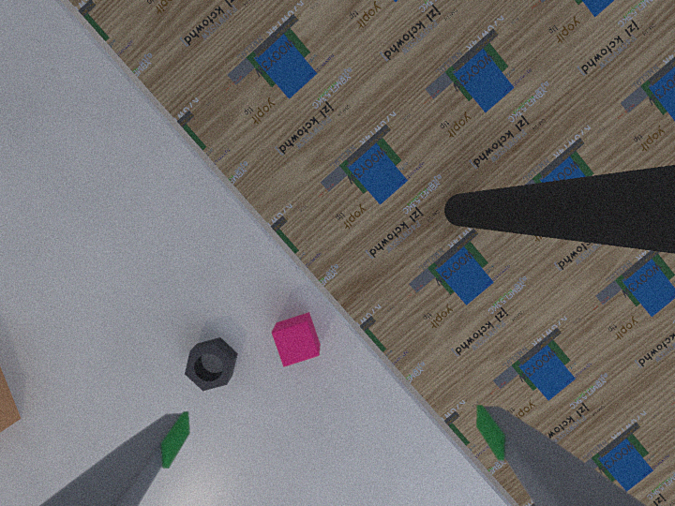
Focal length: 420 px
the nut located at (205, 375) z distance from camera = 10.1 in
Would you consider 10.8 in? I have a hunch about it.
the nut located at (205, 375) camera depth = 10.1 in
